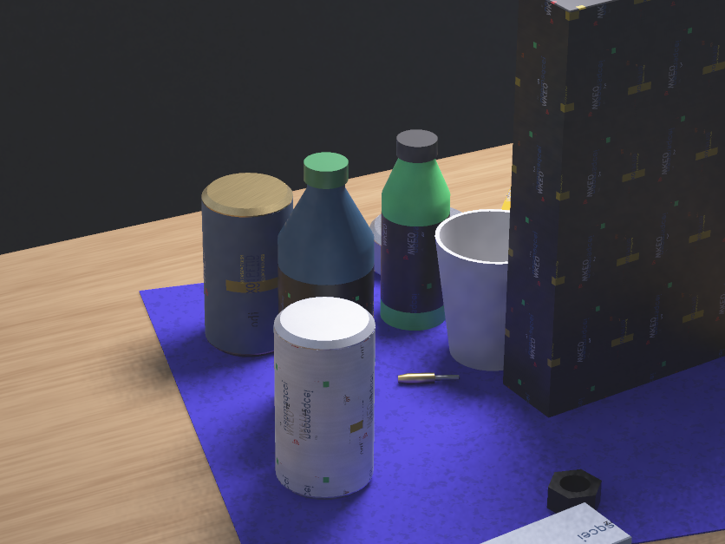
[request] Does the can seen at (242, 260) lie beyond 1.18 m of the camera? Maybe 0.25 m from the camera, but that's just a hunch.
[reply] Yes
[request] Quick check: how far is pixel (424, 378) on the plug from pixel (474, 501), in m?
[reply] 0.15
